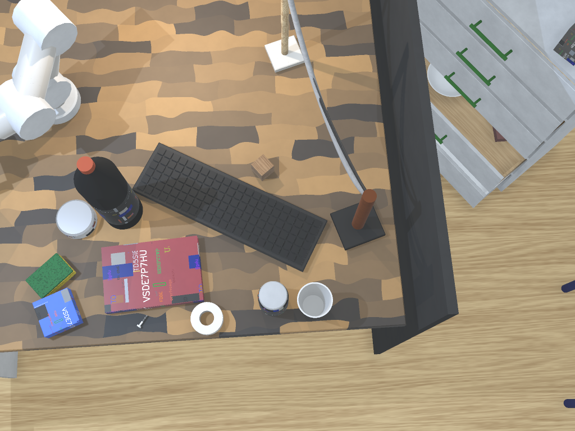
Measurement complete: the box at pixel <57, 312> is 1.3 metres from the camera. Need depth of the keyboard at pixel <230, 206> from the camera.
1.37 metres
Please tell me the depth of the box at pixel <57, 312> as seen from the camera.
1.3 metres
